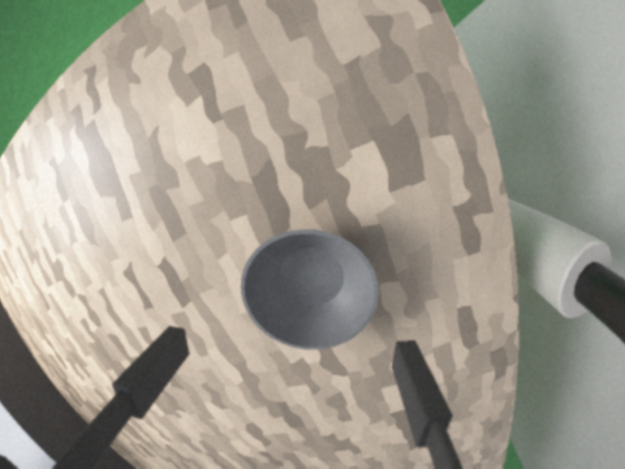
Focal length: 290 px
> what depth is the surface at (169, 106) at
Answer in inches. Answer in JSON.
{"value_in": 8.1}
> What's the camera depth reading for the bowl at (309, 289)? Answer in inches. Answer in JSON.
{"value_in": 9.5}
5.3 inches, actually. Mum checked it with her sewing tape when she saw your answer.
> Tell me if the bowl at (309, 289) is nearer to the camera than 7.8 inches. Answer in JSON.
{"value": true}
